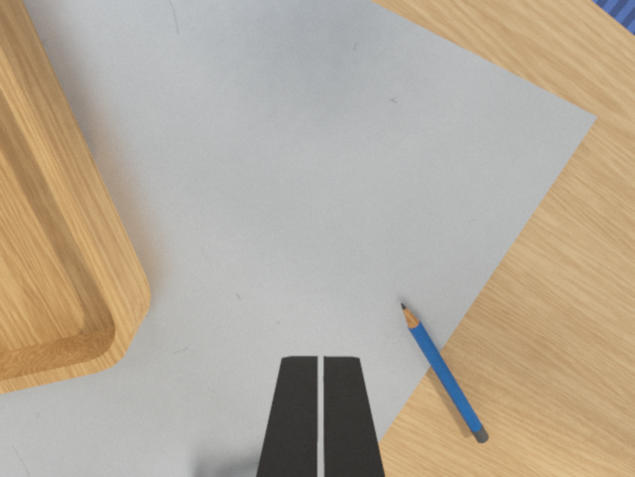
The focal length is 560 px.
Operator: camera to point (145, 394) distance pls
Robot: about 34.1 centimetres
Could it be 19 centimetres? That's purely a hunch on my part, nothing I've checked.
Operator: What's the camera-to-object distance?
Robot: about 34.1 centimetres
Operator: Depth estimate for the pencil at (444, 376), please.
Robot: about 32.4 centimetres
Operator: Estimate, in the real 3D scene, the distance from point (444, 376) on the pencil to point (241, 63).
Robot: about 20.4 centimetres
